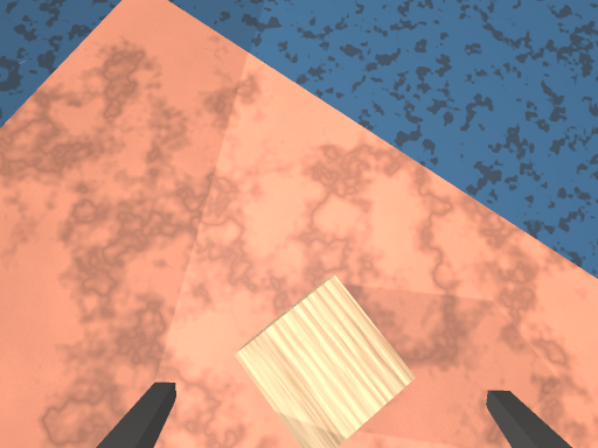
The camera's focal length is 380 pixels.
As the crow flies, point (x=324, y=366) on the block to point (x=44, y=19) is 9 inches.
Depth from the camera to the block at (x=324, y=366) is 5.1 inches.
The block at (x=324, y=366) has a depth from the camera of 5.1 inches.
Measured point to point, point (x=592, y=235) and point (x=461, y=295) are 3 inches apart.
